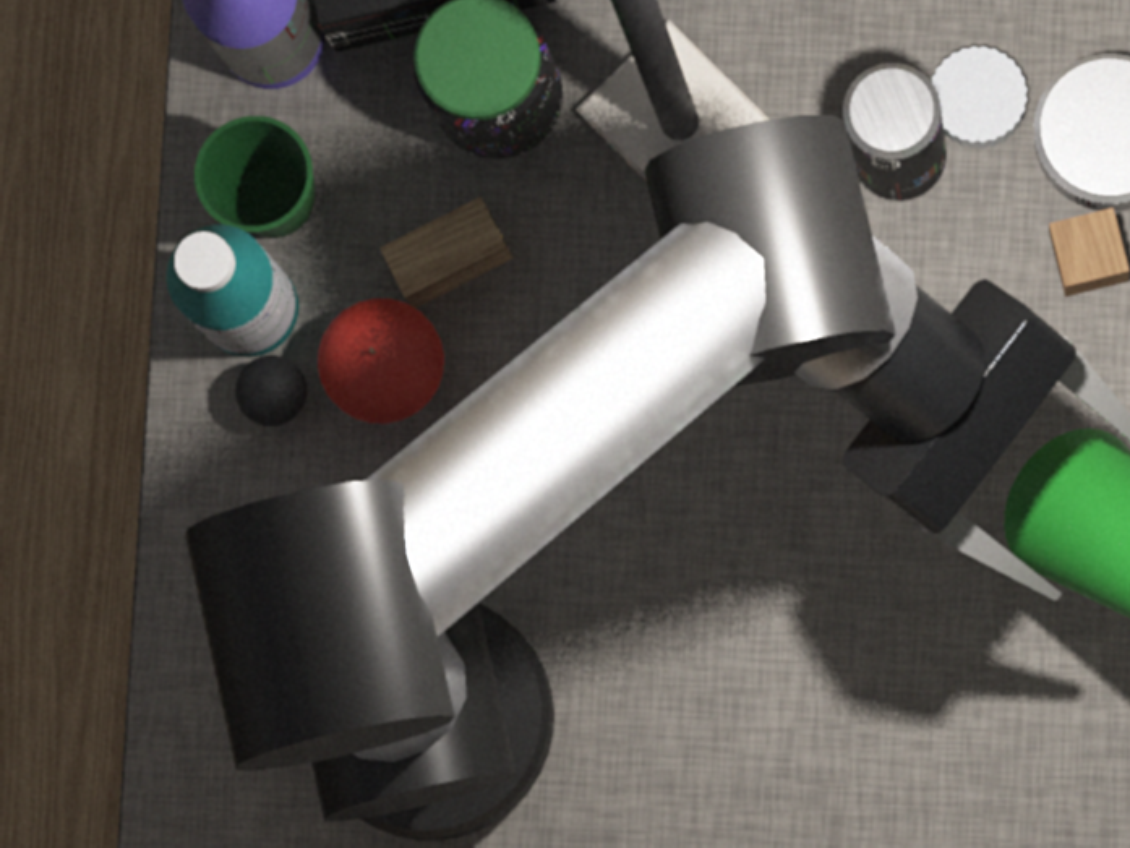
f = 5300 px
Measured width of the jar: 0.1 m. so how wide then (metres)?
0.1 m
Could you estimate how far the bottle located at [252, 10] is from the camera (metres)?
3.96 m
